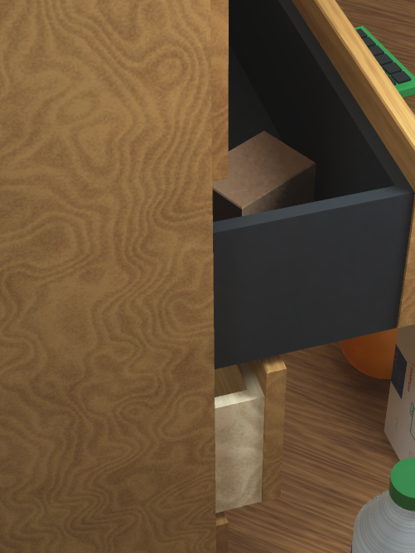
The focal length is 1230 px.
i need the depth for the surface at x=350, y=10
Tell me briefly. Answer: Measured from the camera, the surface at x=350, y=10 is 1475 mm away.
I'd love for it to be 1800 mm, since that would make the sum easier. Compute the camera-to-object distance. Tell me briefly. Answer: The surface at x=350, y=10 is at a depth of 1475 mm.
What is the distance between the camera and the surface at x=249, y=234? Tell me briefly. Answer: The distance from the camera to the surface at x=249, y=234 is 626 mm.
